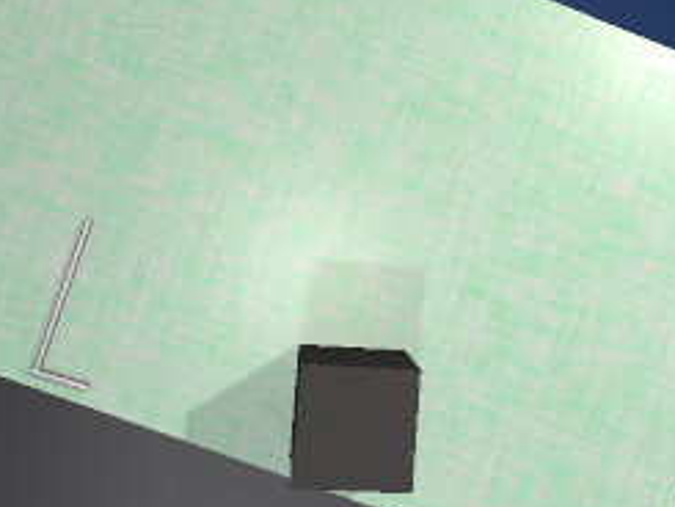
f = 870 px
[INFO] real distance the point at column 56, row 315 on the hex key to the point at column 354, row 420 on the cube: 5.9 in.
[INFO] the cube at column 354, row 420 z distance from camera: 14.9 in.
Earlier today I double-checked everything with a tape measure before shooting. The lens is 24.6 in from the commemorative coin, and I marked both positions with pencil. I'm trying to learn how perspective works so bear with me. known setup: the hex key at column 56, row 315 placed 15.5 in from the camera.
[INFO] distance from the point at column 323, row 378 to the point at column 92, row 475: 4.8 in.
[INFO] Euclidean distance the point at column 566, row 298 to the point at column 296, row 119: 6 in.
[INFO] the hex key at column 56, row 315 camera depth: 15.5 in.
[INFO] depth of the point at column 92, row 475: 15.8 in.
